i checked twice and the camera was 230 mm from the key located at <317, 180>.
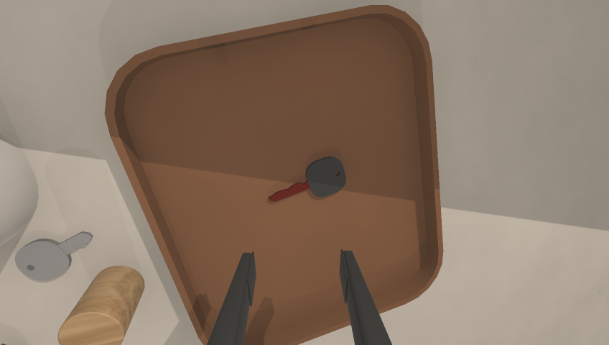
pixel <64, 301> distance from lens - 217 mm
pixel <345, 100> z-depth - 221 mm
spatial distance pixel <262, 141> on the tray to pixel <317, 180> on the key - 52 mm
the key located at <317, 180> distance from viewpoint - 230 mm
